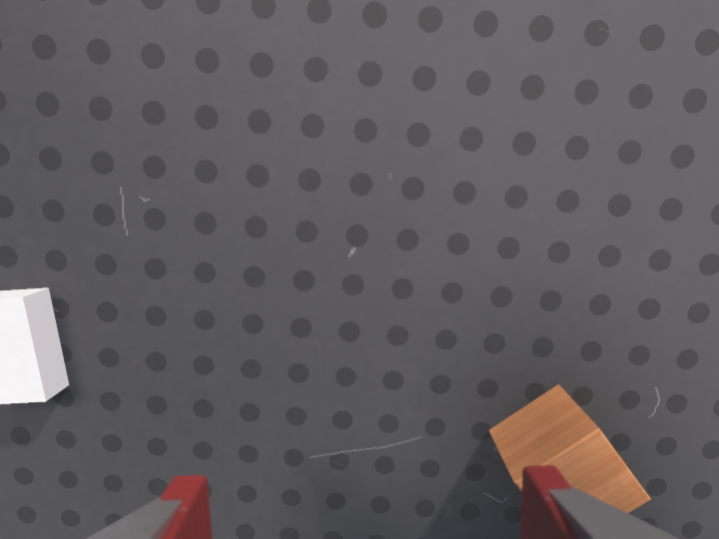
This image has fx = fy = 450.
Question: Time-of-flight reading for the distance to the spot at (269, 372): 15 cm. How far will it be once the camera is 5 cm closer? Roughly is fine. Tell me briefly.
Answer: It works out to 10 cm.

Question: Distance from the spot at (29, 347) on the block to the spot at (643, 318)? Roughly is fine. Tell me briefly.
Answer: 19 cm

